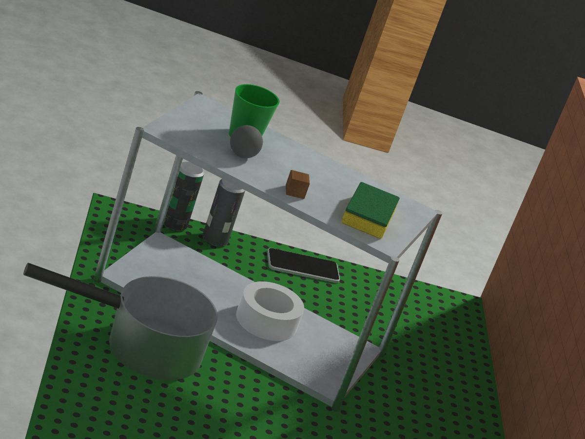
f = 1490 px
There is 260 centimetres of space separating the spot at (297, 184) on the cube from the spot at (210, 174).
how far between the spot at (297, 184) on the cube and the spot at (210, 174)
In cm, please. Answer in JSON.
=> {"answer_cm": 260}
